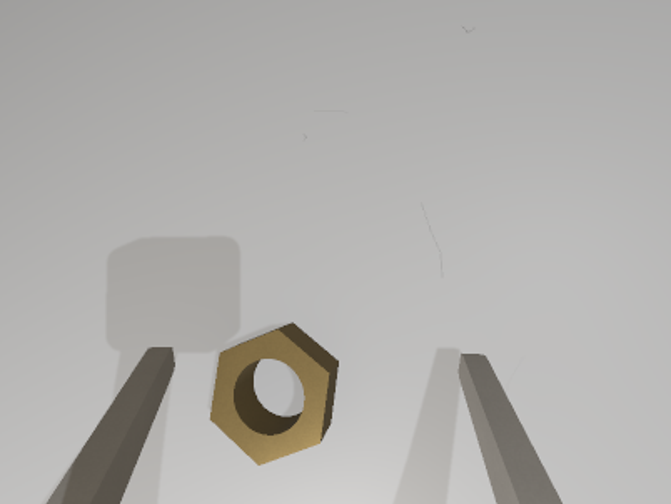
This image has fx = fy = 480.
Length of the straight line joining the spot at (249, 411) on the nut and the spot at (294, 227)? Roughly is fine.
7 centimeters
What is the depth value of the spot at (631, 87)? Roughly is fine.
About 17 centimeters.
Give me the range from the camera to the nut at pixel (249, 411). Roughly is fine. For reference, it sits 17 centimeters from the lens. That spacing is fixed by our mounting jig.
17 centimeters, as you mentioned.
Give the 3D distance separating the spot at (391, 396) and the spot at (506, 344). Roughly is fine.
It comes to 4 centimeters.
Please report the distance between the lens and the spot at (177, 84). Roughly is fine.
That's 19 centimeters.
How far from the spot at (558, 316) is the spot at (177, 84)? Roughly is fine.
17 centimeters
